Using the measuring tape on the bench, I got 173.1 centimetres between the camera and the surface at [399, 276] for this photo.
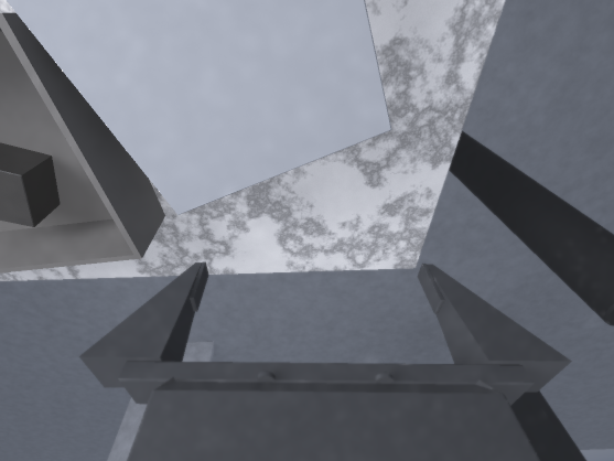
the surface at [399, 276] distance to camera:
173.1 centimetres
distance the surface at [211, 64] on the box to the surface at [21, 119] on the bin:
18.4 centimetres
